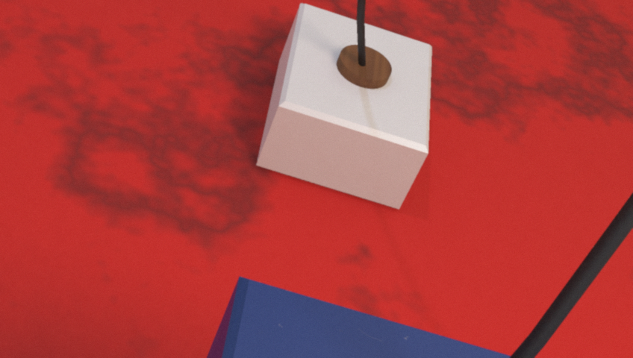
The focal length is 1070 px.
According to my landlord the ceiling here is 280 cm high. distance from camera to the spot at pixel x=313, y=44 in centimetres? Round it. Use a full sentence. The depth at the spot at pixel x=313, y=44 is 47 cm.
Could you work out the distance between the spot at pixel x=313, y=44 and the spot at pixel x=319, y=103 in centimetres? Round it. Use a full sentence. Taking depth into account, the spot at pixel x=313, y=44 and the spot at pixel x=319, y=103 are 4 cm apart.
